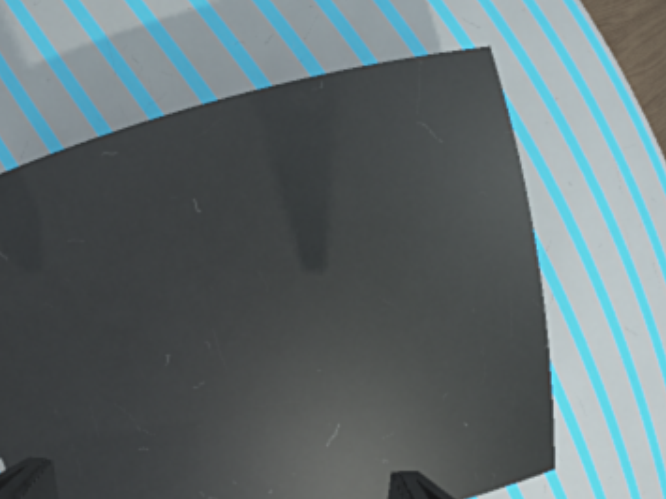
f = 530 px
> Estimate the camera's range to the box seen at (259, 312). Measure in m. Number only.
0.166
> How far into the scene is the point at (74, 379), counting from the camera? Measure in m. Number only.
0.16
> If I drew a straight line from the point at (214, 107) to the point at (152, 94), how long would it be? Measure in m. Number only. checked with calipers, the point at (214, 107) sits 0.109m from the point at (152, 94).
0.109
